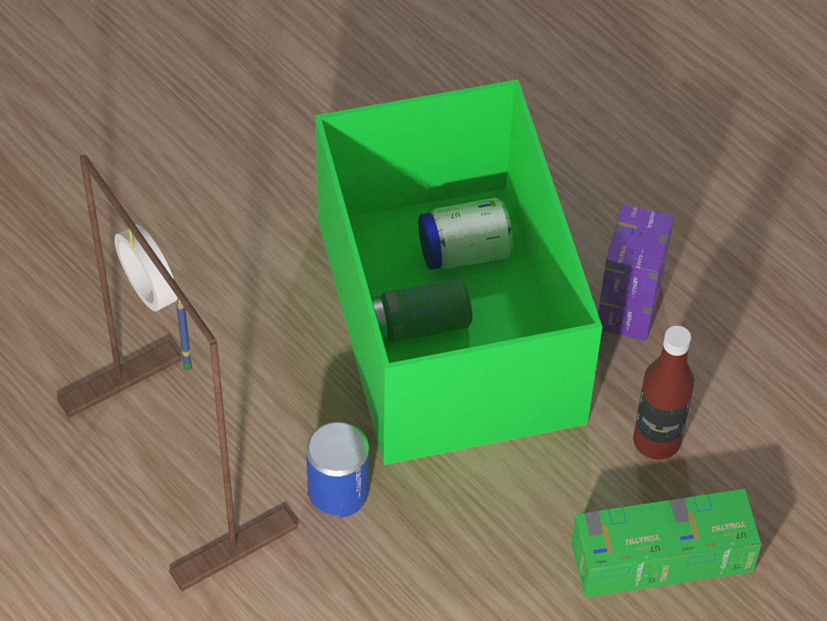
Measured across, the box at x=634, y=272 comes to 0.07 meters.
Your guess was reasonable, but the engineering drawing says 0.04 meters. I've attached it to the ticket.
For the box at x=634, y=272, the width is 0.04 meters.
